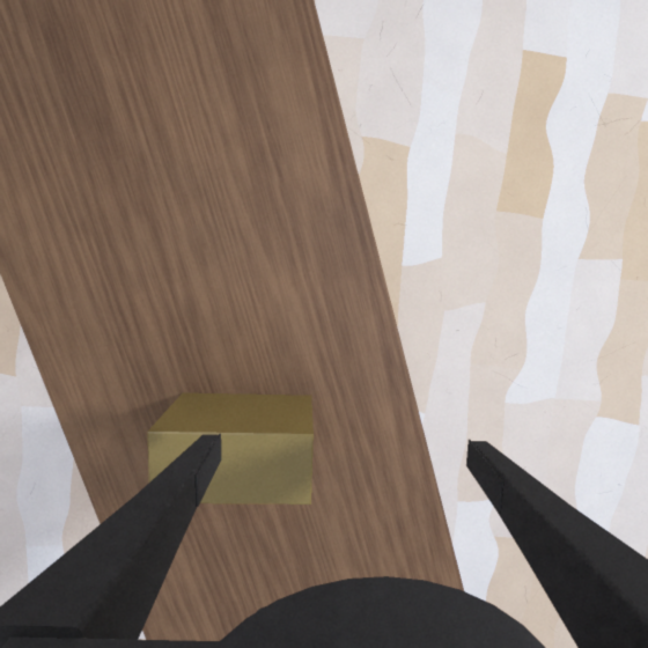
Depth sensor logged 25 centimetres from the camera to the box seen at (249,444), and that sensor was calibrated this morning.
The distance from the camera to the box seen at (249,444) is 25 centimetres.
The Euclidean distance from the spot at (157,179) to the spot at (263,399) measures 17 centimetres.
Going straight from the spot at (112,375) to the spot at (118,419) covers 3 centimetres.
